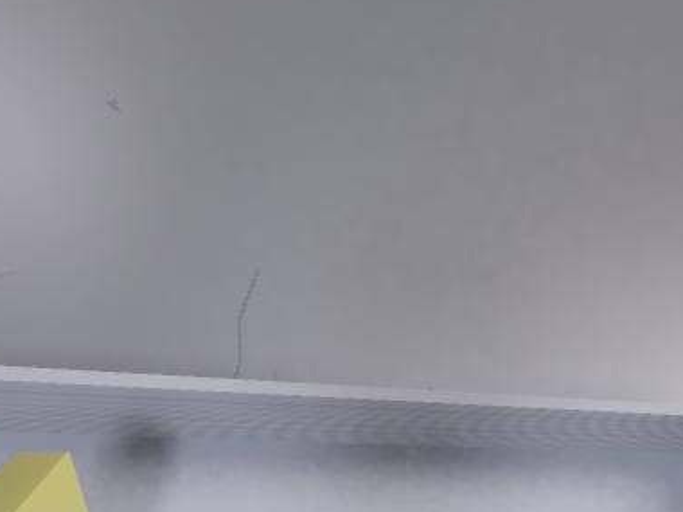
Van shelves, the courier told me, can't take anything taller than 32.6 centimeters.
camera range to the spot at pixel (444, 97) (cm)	19.9
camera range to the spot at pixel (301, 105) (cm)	18.8
